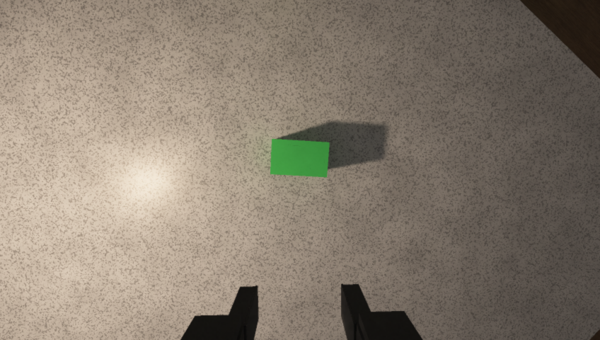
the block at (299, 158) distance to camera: 32.6 cm
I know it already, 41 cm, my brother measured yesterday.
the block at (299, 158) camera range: 41 cm
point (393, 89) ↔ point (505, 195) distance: 32 cm
